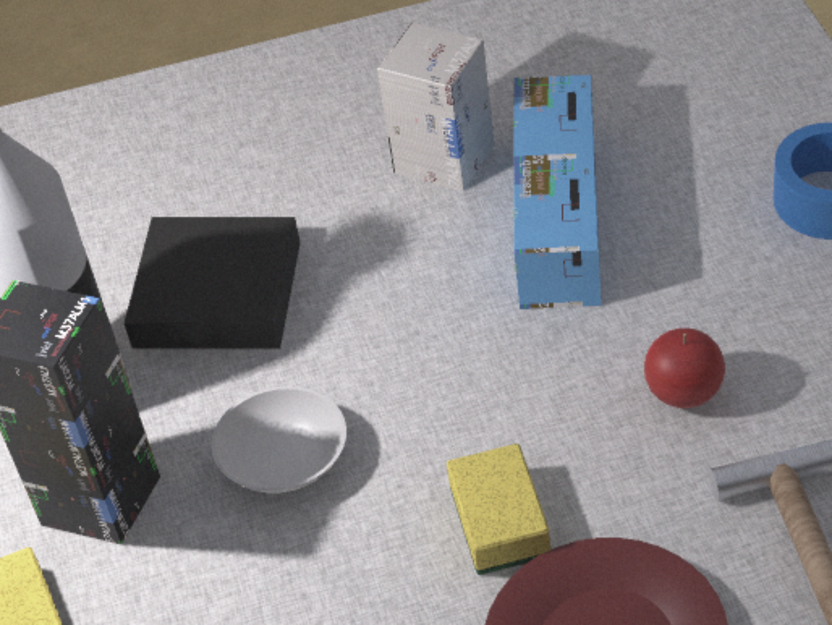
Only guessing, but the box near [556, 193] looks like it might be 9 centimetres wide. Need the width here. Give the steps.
Distance from the camera ≈ 168.5 cm
Edges: (515, 193), (596, 190)
Size in pixels = √((596 − 515)² + (193 − 190)²) = 81 px
Focal length ≈ 1930 px
Physical size = distance from the camera × size in pixels / focal length = 168.5 × 81 / 1930 = 7.1 cm
